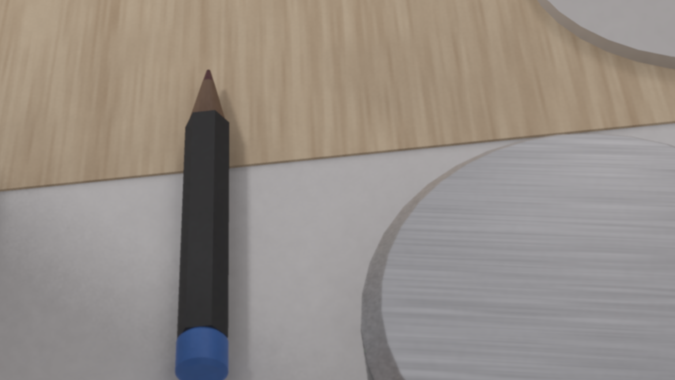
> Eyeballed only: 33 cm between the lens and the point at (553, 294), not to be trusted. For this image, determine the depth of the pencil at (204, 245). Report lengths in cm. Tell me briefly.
About 26.2 cm from the camera.
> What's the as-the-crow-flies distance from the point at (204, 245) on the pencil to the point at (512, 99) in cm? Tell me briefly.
About 8.6 cm, straight-line.
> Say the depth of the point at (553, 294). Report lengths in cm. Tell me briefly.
21.5 cm.
